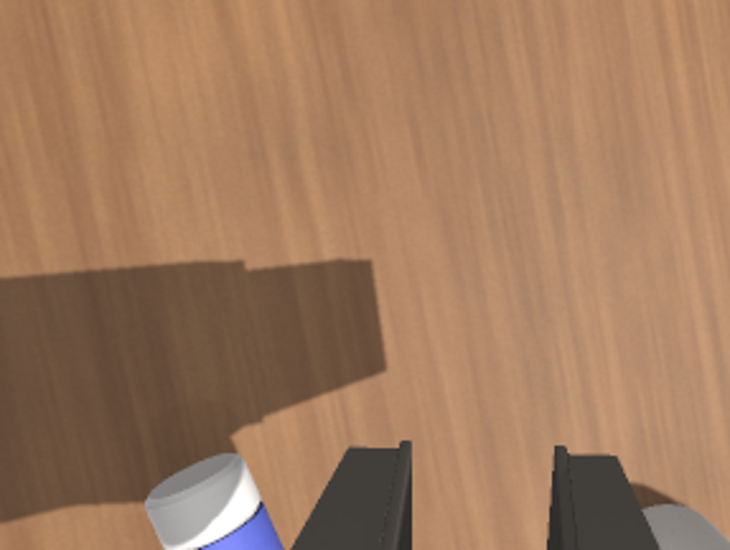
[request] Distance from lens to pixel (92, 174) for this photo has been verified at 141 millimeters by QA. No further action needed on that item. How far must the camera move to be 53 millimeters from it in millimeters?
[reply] Going by the figure you gave, it's 88 millimeters.
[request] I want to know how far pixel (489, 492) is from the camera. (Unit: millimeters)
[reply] 147 millimeters.
